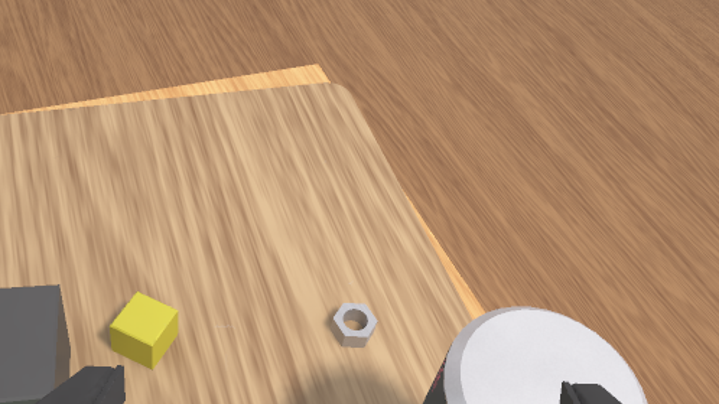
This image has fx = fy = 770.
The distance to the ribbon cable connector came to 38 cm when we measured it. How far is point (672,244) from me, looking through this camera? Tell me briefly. About 158.7 cm.
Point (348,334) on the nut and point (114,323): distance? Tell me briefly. Around 10.8 cm, point to point.
